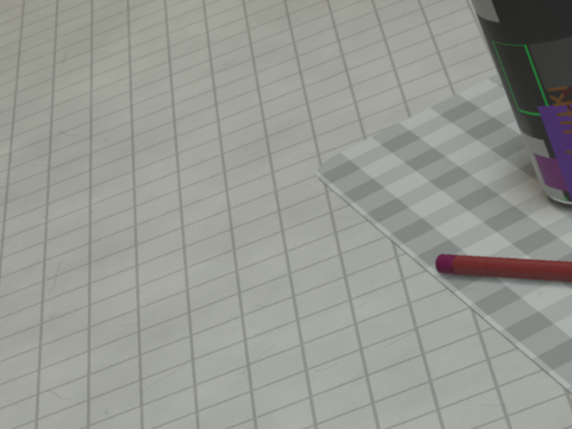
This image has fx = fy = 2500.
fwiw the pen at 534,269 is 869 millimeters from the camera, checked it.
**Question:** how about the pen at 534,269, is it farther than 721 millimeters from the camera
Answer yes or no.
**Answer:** yes

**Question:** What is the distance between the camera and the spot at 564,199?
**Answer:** ~909 millimeters

